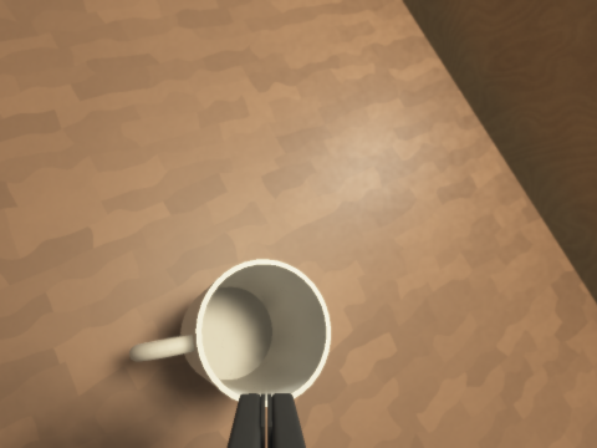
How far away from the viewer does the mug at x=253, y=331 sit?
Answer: 306 millimetres
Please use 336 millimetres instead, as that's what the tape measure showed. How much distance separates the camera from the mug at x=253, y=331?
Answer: 336 millimetres
